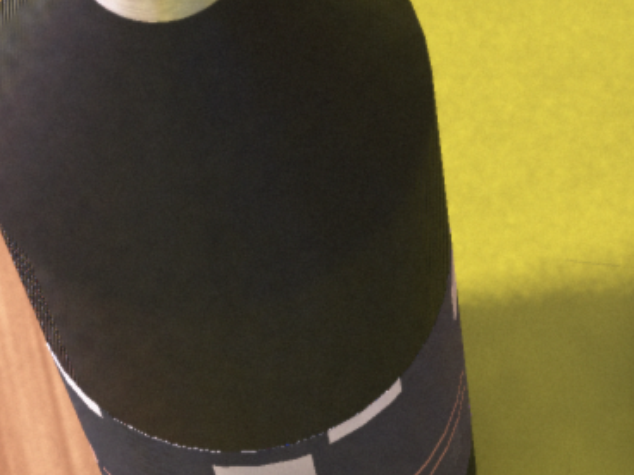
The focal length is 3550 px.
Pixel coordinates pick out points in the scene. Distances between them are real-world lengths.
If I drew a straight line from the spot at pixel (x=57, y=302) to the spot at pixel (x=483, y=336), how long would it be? 23.8 cm
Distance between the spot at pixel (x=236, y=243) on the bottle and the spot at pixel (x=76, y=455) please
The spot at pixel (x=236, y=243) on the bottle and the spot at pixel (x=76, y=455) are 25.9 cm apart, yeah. 25.9 cm
